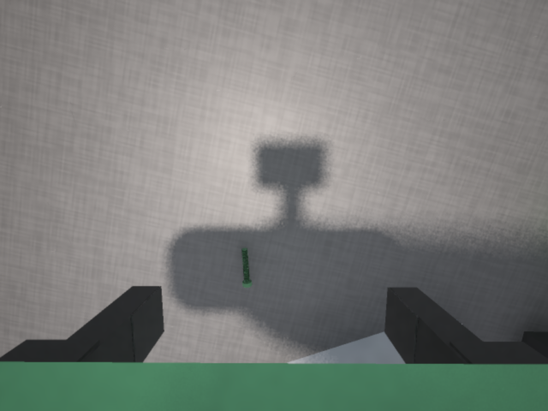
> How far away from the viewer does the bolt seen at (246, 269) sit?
19.9 centimeters
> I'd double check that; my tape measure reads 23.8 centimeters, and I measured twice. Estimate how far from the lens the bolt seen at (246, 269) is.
23.8 centimeters
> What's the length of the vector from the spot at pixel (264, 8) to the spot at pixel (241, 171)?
13.4 centimeters
